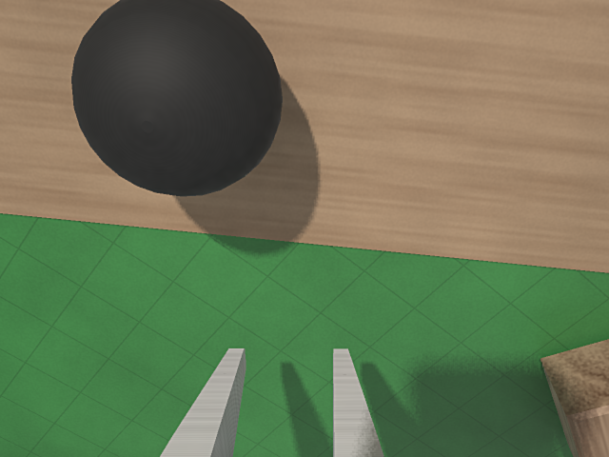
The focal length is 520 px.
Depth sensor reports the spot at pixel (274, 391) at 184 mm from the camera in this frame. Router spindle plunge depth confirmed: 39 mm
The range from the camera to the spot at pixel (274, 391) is 184 mm.
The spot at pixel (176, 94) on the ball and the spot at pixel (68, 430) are 161 mm apart.
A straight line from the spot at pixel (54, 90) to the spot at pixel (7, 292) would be 72 mm long.
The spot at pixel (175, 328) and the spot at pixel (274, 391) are 41 mm apart.
